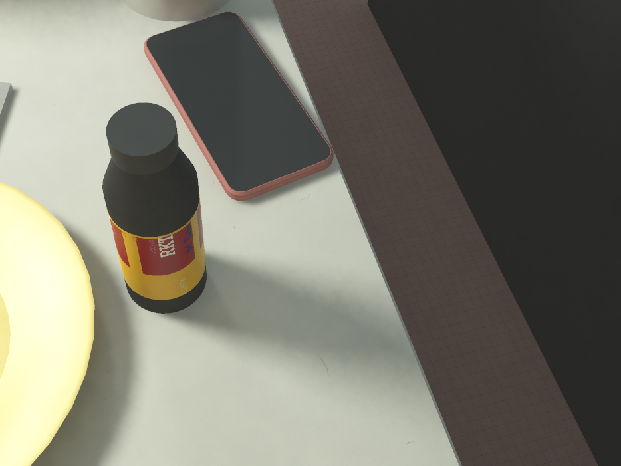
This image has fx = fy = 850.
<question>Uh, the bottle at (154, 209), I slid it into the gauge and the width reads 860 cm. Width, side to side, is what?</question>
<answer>860 cm can't be right. It looks like about 4.3 cm.</answer>
